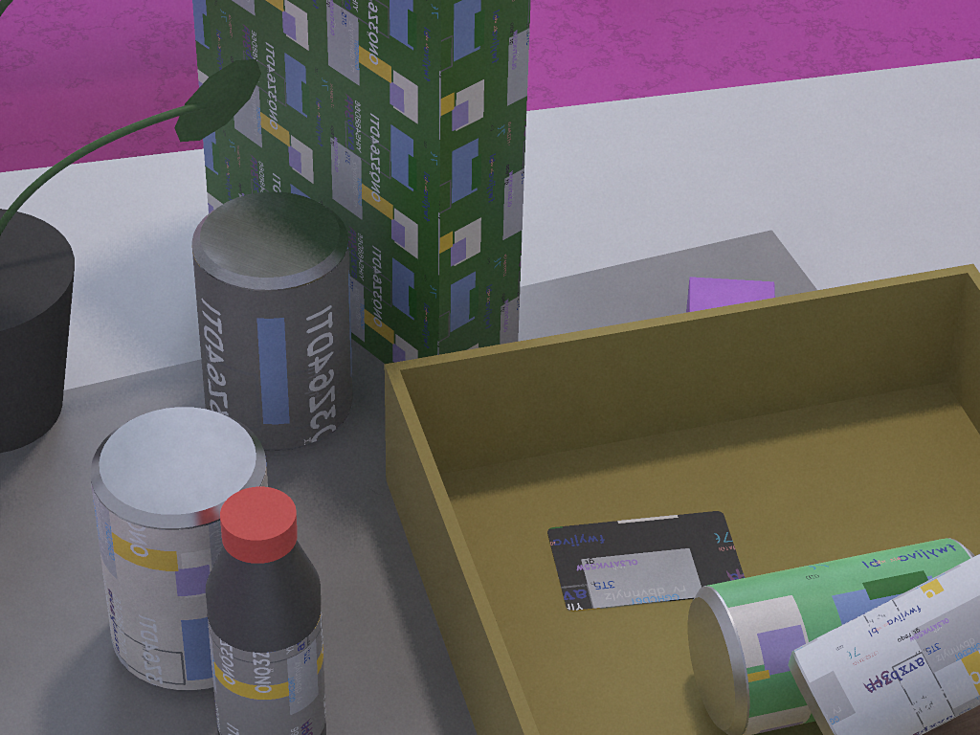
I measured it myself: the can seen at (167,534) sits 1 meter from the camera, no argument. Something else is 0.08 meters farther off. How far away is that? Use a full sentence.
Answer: That would be 1.08 meters.
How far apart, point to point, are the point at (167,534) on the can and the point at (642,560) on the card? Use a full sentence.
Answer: A straight line from the point at (167,534) on the can to the point at (642,560) on the card would be 0.256 meters long.
